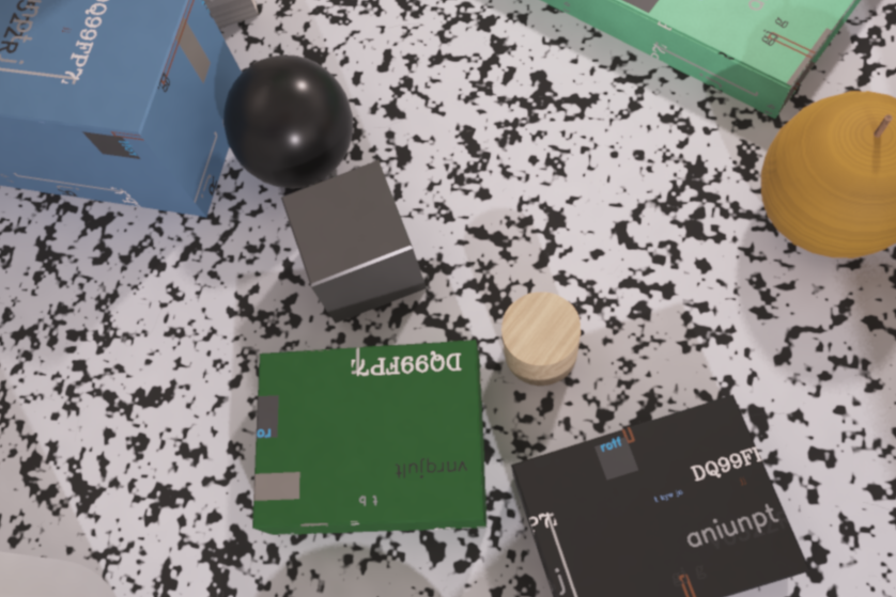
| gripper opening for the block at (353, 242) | 0.04 m |
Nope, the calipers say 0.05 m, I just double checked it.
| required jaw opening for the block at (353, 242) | 0.05 m |
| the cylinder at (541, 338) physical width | 0.03 m |
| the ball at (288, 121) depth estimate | 0.4 m |
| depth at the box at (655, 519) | 0.35 m |
